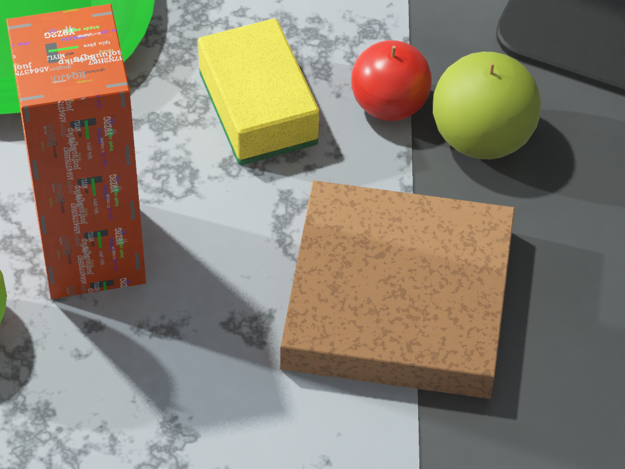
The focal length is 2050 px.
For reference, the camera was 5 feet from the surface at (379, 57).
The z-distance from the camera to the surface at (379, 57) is 5 feet.
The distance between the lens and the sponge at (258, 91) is 5 feet.
